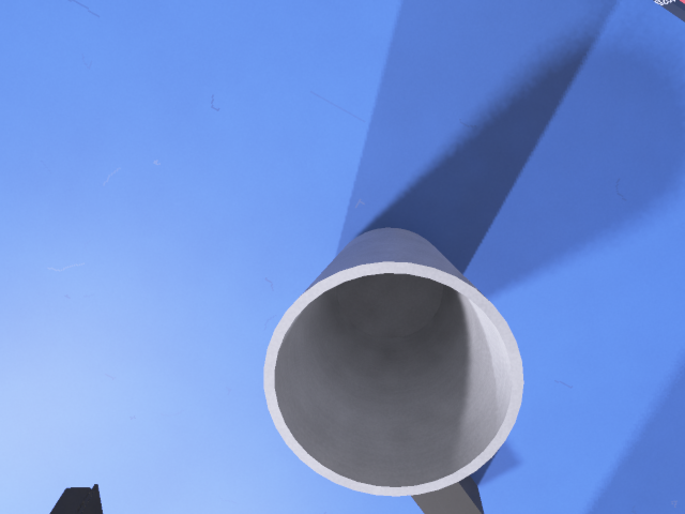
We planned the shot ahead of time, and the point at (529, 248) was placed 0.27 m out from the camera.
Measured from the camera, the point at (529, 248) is 0.27 m away.
